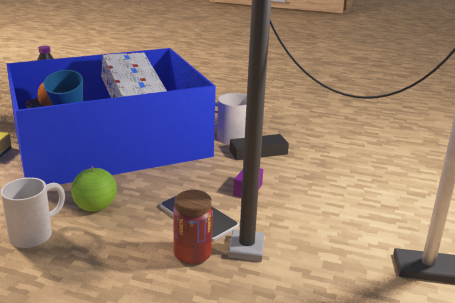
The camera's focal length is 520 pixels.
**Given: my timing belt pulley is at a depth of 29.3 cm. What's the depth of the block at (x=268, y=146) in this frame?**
117.1 cm

